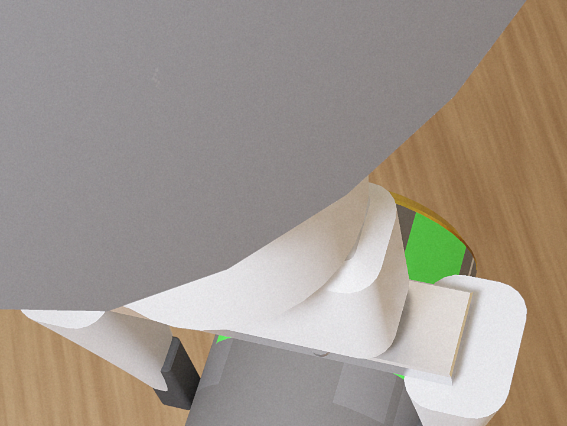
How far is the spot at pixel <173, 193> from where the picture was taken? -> 17.8 cm.
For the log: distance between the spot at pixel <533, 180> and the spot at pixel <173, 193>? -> 63.4 cm.
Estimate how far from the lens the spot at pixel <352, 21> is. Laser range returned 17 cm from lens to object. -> 17 cm.
